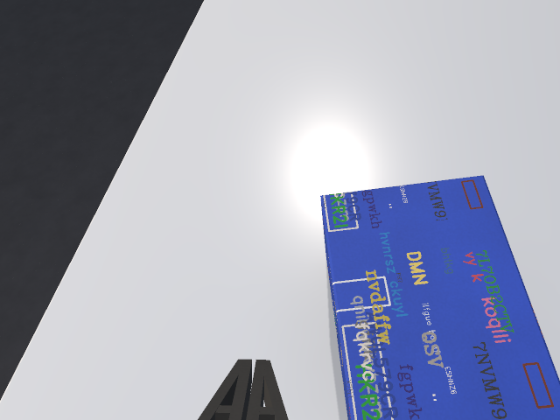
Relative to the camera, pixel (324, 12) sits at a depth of 32 centimeters.
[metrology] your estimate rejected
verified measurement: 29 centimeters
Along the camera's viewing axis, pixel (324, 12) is 29 centimeters out.
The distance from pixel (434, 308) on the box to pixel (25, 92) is 156 centimeters.
